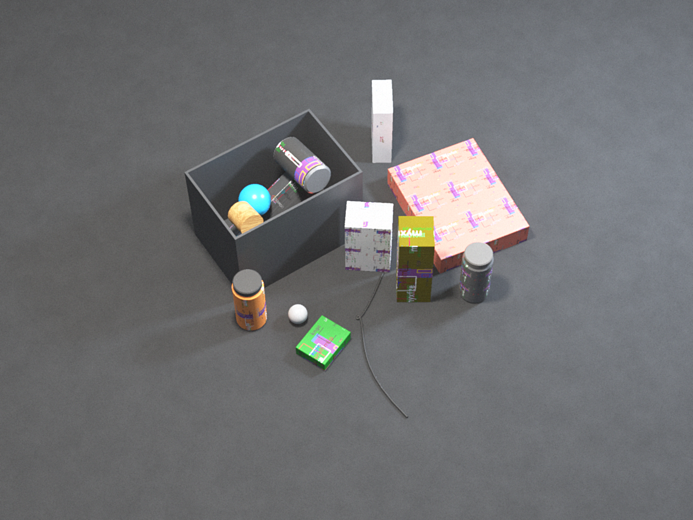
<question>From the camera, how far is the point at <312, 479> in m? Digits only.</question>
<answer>2.64</answer>
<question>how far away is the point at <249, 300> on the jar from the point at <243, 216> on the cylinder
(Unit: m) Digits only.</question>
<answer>0.17</answer>
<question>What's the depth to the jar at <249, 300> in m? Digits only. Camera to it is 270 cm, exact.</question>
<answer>2.7</answer>
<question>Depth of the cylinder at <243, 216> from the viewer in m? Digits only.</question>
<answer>2.72</answer>
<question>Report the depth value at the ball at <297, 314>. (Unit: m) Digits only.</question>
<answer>2.78</answer>
